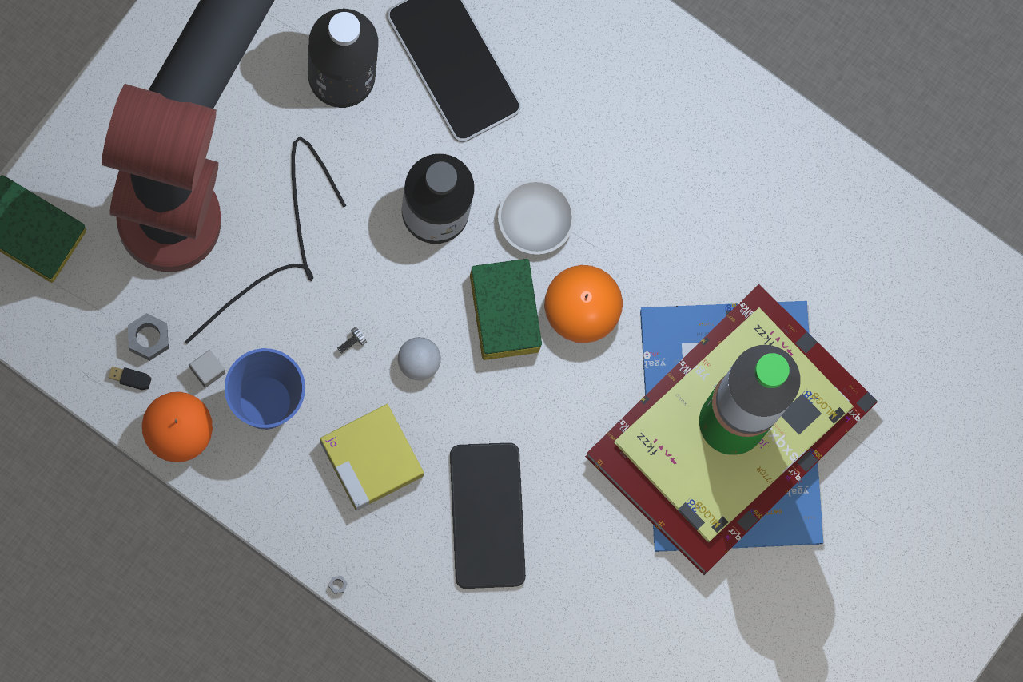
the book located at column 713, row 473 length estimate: 0.2 m
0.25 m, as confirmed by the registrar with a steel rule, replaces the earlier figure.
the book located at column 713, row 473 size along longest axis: 0.25 m
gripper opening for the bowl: 0.09 m
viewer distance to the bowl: 4.64 m
